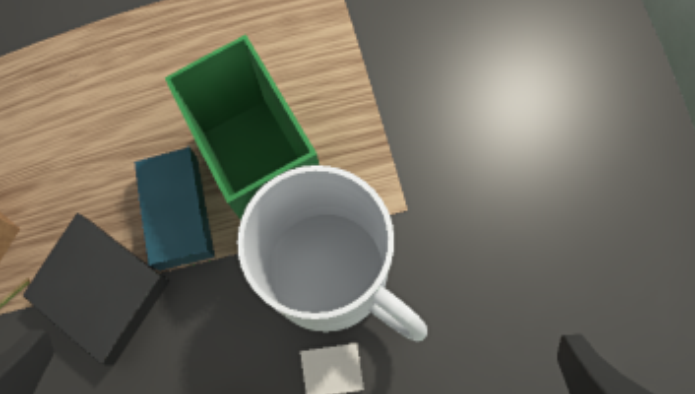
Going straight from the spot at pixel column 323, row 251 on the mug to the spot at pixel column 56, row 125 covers 9 inches.
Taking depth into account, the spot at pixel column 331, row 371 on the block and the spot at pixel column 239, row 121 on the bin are 8 inches apart.
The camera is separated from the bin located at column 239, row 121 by 17 inches.
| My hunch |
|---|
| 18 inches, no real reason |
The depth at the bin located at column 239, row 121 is 17 inches.
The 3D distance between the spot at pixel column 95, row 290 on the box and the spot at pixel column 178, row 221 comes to 3 inches.
